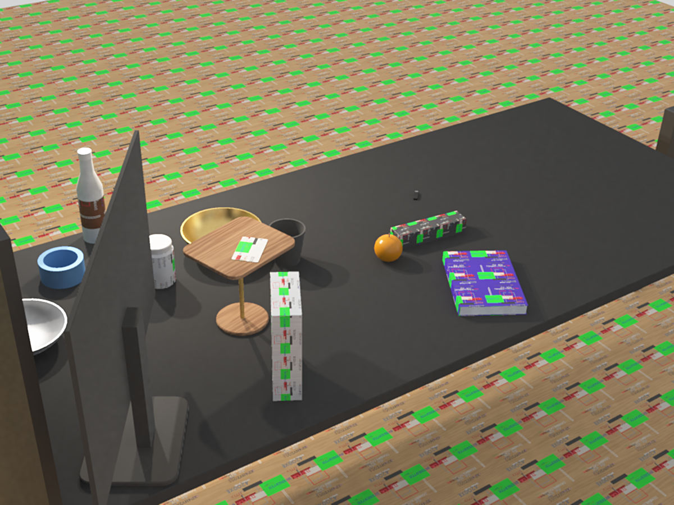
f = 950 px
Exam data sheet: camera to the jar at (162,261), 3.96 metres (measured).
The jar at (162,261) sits 3.96 metres from the camera.
